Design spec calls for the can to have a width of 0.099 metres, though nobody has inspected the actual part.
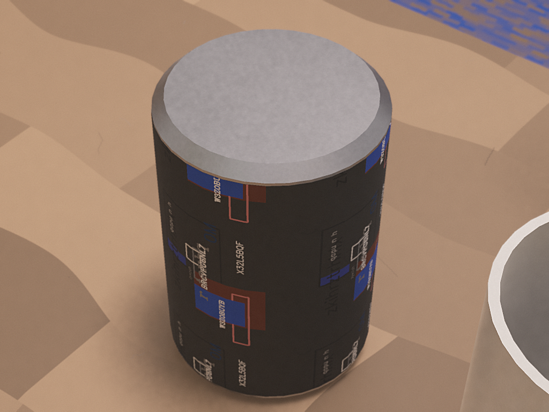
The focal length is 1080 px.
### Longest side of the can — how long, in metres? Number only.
0.126

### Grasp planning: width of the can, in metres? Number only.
0.071

